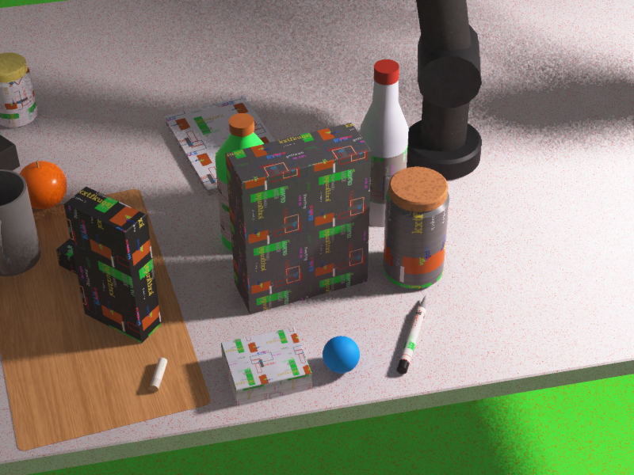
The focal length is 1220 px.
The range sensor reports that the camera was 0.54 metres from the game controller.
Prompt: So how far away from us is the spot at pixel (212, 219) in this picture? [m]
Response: 1.61 metres.

